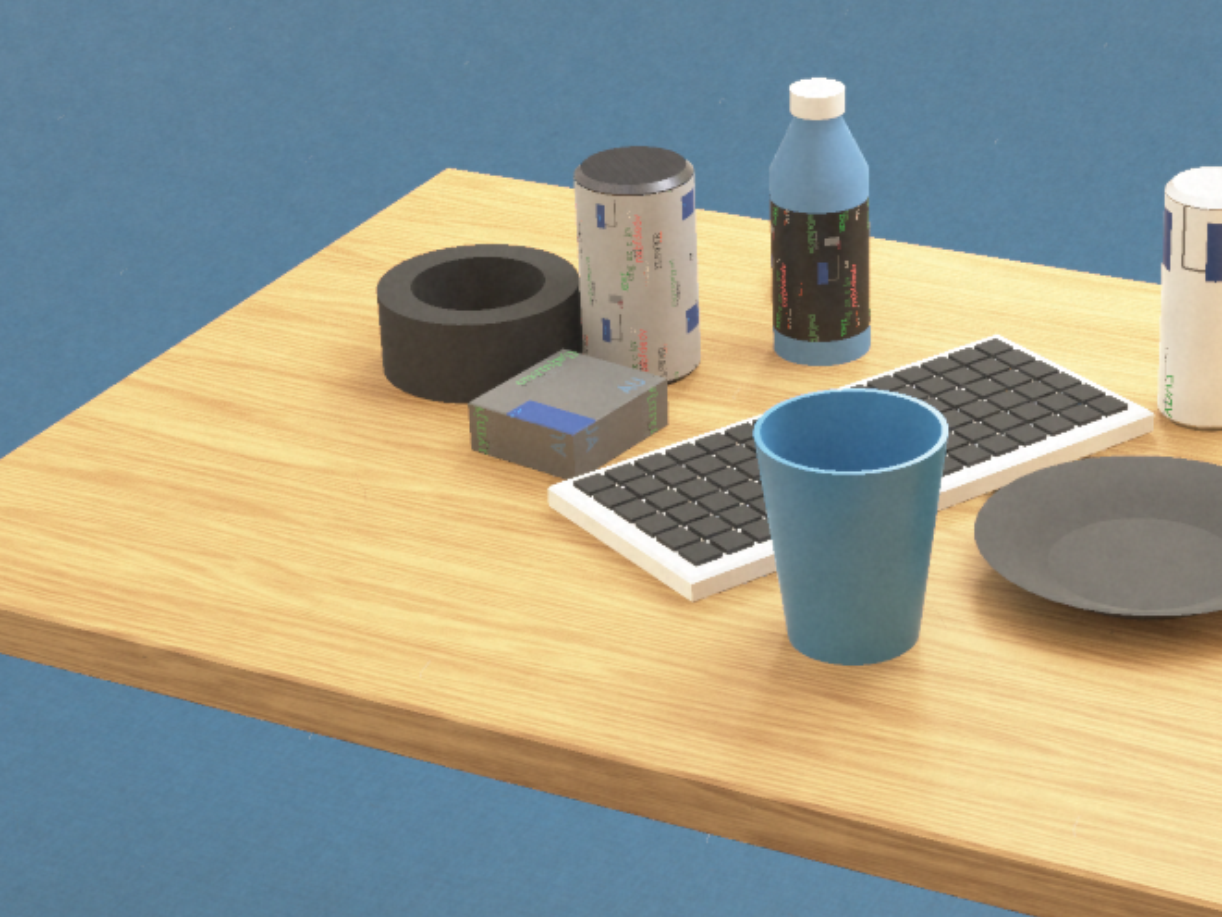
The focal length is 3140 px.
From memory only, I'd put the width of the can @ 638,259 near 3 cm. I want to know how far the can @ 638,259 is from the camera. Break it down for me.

Physical span ≈ 6.4 cm
Edge pixels: (579, 267), (695, 263)
Span in the image = √((695 - 579)² + (267 - 263)²) = 116 px
Depth = focal length · physical span / span in the image = 3140 · 6.4 / 116 = 173.2 cm
